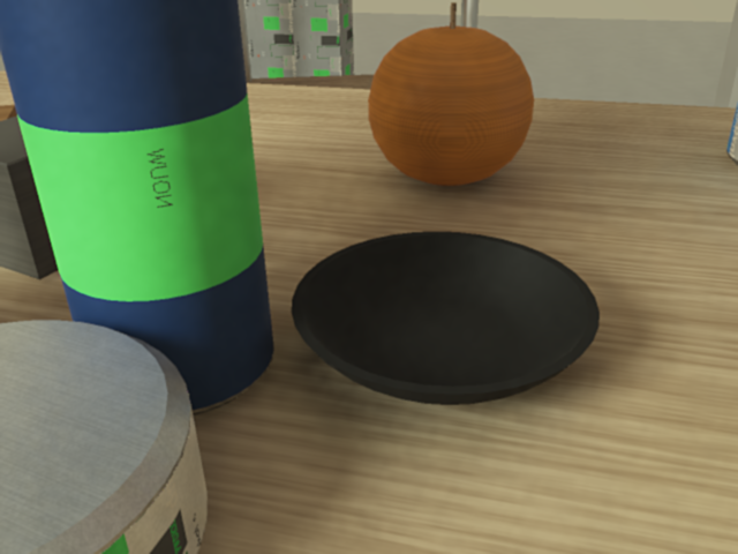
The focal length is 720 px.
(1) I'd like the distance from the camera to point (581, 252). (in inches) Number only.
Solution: 10.7
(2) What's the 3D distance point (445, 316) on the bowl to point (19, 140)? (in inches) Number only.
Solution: 6.6
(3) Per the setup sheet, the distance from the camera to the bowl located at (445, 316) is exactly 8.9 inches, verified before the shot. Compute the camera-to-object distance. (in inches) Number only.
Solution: 8.9
